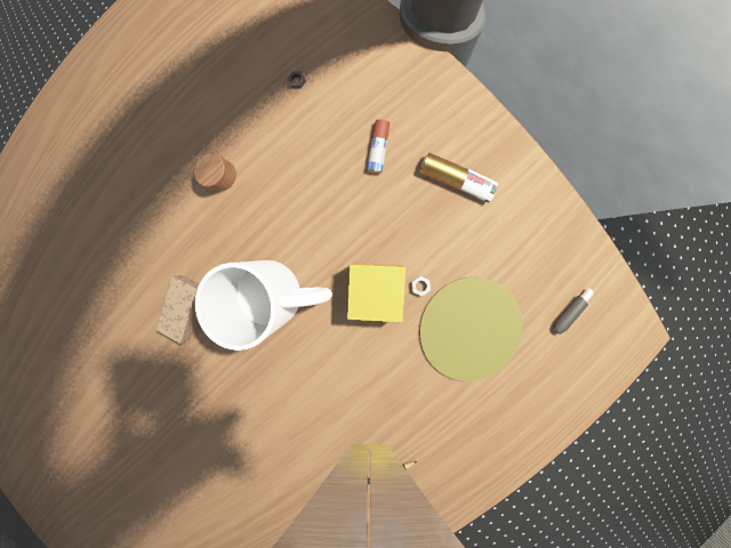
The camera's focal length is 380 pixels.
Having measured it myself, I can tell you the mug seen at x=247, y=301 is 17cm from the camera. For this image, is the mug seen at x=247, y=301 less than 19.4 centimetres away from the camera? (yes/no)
Yes.
